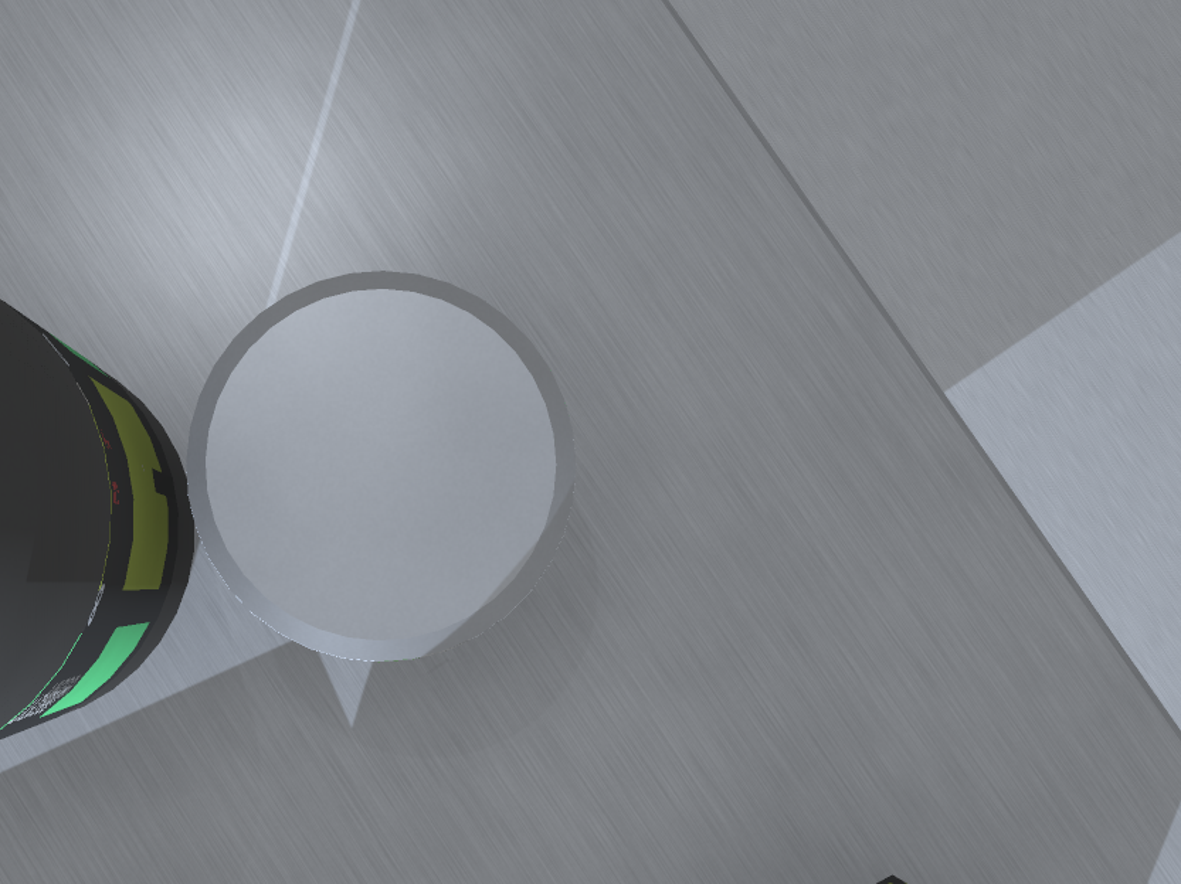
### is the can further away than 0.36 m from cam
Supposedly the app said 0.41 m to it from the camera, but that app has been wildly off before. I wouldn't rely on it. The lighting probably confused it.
Yes

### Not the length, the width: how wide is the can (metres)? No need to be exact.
The can measures 0.07 m across.

